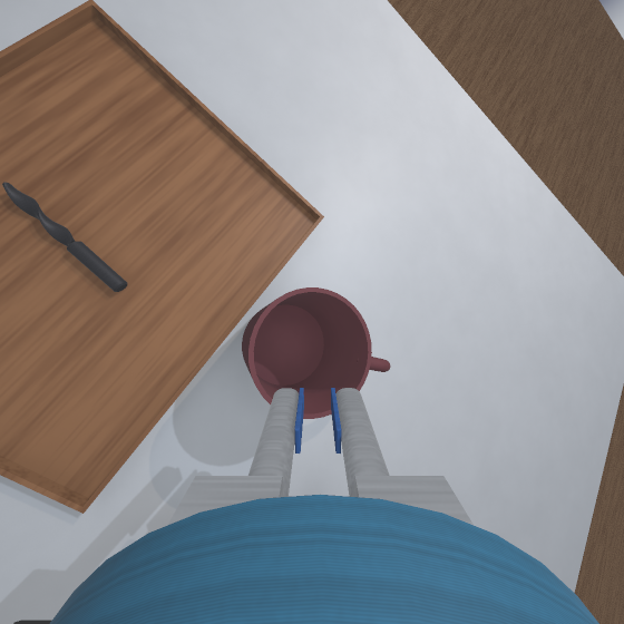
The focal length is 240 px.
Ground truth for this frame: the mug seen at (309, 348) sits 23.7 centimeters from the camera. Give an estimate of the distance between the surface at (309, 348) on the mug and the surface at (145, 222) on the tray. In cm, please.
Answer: 17.8 centimeters.
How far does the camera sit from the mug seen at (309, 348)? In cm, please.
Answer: 23.7 centimeters.
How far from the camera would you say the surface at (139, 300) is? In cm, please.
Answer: 19.6 centimeters.
